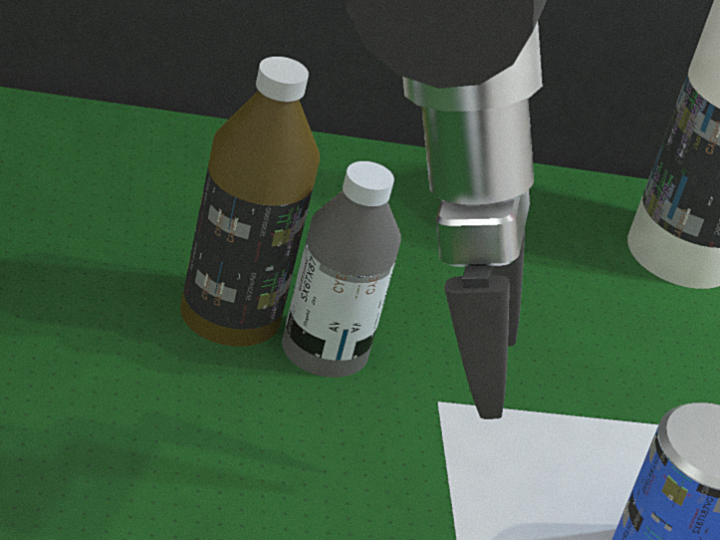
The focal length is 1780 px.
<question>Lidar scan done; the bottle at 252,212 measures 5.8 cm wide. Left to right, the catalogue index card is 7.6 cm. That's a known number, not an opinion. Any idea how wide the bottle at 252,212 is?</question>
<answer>5.8 cm</answer>
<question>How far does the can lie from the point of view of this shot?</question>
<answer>90.8 cm</answer>
